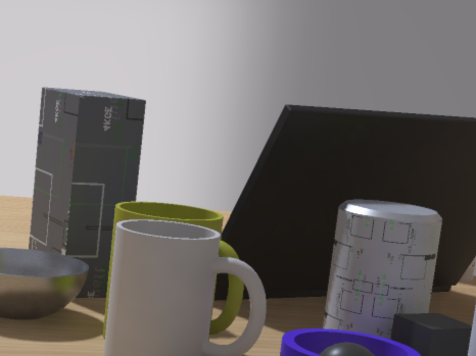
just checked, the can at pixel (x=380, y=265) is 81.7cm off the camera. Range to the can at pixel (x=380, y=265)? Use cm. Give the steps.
Depth ≈ 81.7 cm (from the question)
There's nothing to calculate: the depth is 81.7 cm.
